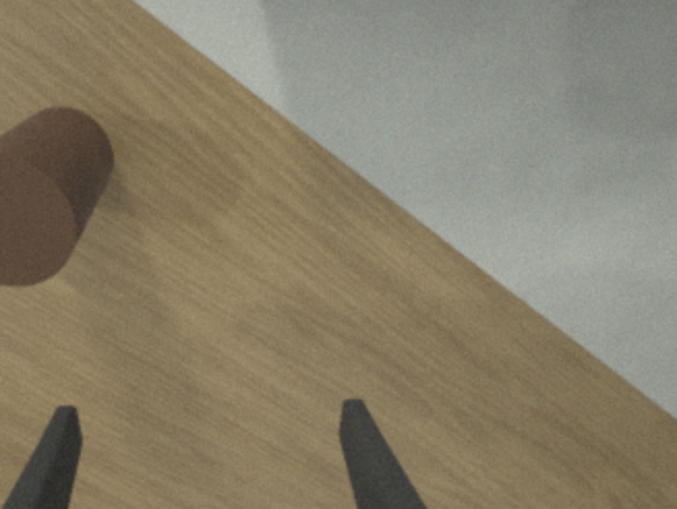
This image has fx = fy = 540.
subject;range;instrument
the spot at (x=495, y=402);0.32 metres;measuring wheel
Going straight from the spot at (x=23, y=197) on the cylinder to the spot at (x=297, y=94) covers 0.12 metres.
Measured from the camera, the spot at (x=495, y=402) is 0.32 metres away.
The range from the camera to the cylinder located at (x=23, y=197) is 0.14 metres.
